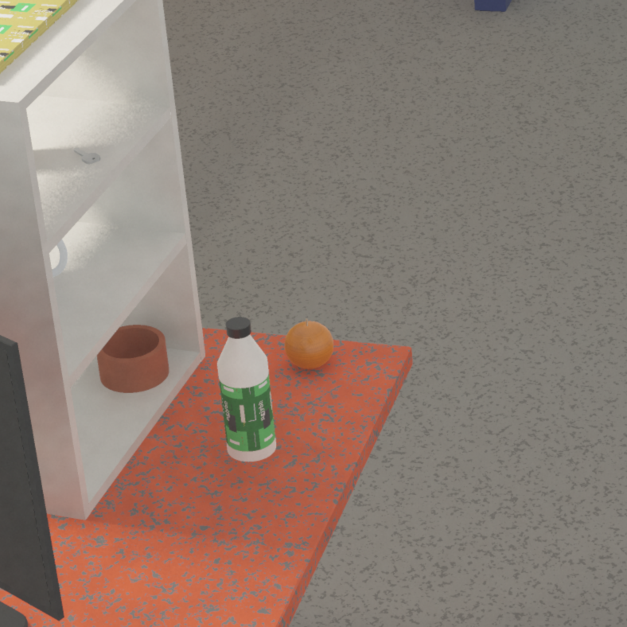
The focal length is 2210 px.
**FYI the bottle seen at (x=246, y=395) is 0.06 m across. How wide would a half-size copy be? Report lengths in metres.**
Going by the figure you gave, it's 0.03 m.

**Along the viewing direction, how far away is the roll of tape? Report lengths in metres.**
The camera is 2.85 m from the roll of tape.

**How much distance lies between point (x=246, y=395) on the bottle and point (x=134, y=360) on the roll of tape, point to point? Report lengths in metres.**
0.22 m

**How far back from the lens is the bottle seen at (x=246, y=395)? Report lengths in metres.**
The camera is 2.68 m from the bottle seen at (x=246, y=395).

